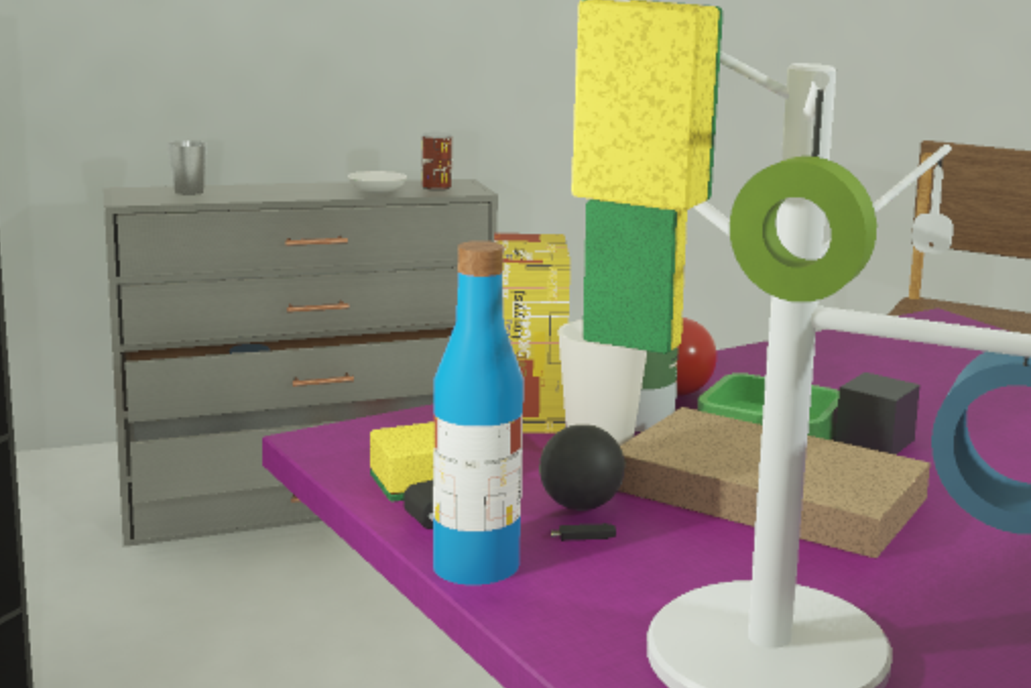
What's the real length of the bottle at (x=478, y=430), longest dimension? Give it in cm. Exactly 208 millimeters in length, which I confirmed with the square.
Along its longest axis, the bottle at (x=478, y=430) measures 20.8 cm.

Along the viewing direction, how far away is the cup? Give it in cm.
The z-distance from the camera to the cup is 95.3 cm.

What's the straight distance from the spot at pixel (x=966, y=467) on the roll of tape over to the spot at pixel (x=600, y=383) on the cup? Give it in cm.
Taking depth into account, the spot at pixel (x=966, y=467) on the roll of tape and the spot at pixel (x=600, y=383) on the cup are 35.2 cm apart.

